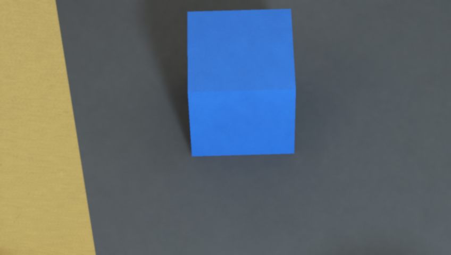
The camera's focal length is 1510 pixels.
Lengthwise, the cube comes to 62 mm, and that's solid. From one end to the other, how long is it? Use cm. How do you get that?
Real size ~ 6.2 cm (your figure)
So the length is 6.2 cm.
